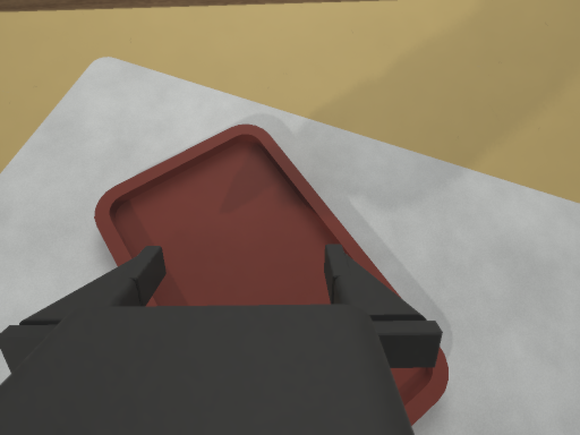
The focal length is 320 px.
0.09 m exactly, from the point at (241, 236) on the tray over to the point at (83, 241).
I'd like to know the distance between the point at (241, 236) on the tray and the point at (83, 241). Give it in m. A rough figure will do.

0.09

